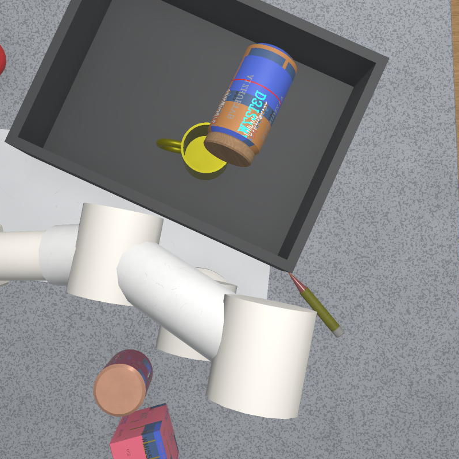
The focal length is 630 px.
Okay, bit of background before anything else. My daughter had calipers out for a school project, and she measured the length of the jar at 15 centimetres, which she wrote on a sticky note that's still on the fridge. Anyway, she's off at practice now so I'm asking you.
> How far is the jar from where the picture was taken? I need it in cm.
73.9
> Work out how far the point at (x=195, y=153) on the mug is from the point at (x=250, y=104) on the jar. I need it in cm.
16.1
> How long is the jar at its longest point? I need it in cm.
15
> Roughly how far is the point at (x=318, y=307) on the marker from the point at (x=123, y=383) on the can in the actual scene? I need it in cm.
28.9
